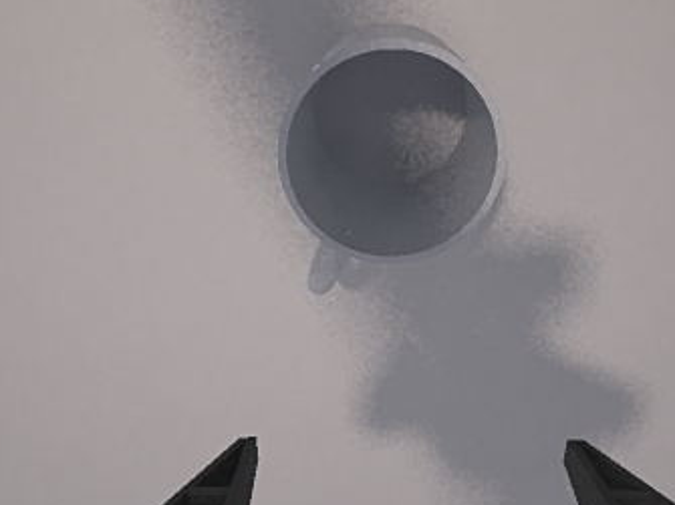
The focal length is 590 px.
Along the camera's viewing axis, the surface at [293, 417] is 0.362 m out.
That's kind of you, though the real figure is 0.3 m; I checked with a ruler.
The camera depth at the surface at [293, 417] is 0.3 m.
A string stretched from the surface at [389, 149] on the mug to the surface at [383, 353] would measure 0.099 m.
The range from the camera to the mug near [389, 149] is 0.236 m.
